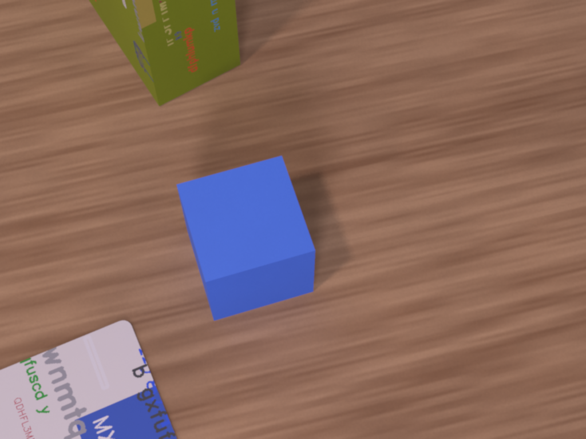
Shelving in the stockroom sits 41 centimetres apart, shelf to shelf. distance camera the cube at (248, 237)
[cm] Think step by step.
Real size ~ 3.5 cm
Endpoints: (194, 252), (304, 220)
Size in pixels = sqrt((304 - 194)**2 + (252 - 220)**2) = 115 px
Focal length ~ 980 px
Distance from the camera = focal length * real size / size in pixels = 980 * 3.5 / 115 = 29.8 cm
